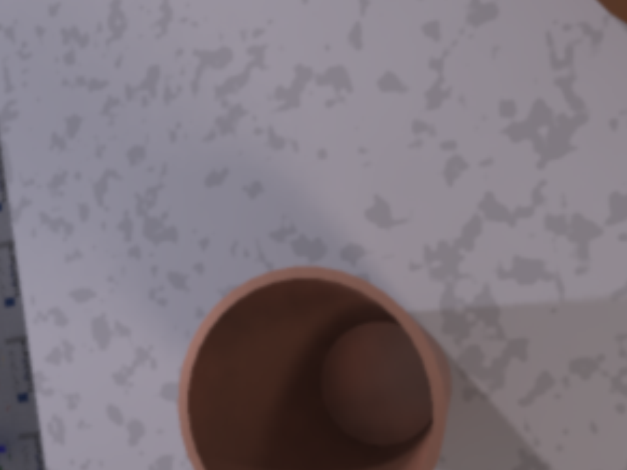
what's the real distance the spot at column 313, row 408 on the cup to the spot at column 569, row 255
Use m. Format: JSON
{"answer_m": 0.104}
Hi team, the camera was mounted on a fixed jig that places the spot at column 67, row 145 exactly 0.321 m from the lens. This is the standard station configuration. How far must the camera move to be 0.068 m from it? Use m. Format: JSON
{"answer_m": 0.253}
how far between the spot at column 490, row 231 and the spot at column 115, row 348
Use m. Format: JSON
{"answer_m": 0.163}
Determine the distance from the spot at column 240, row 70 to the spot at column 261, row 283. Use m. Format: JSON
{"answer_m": 0.134}
